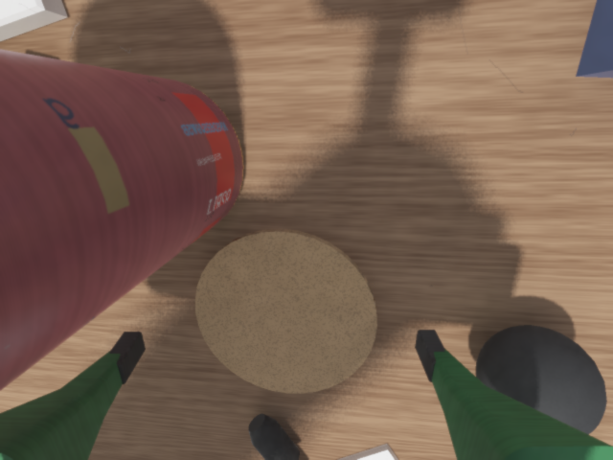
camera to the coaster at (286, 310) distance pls Roughly 165 mm.
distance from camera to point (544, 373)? Maybe 121 mm.
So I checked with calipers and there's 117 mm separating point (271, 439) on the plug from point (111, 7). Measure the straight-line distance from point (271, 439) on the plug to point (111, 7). Straight line: 117 mm.
